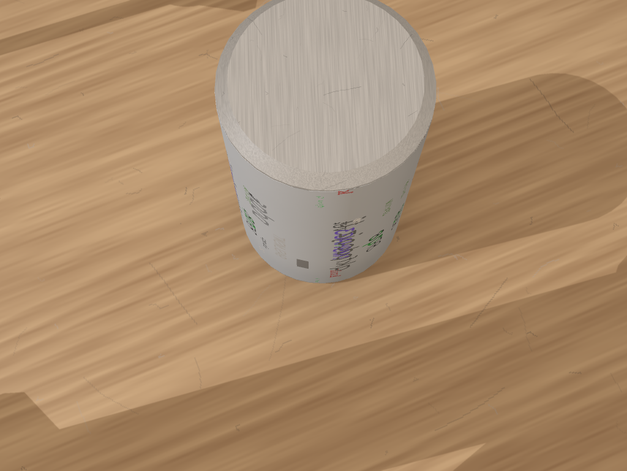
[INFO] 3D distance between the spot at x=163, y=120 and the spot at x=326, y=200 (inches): 5.8
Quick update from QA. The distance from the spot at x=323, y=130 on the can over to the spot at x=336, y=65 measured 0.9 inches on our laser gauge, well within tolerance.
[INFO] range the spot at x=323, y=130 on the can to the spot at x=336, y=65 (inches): 0.9
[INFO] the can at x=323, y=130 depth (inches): 11
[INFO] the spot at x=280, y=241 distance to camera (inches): 13.7
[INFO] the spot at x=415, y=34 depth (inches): 11.5
